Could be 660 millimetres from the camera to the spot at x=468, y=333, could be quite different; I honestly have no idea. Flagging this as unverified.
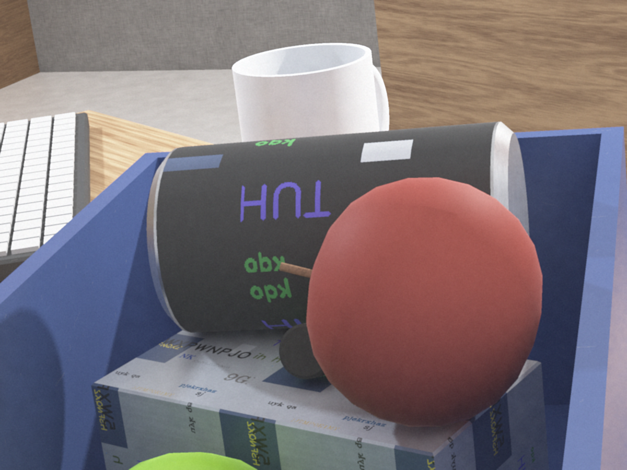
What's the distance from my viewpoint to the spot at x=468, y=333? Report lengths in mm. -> 395 millimetres
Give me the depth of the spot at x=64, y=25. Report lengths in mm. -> 5007 millimetres
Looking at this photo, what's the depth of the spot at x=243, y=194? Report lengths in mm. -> 483 millimetres
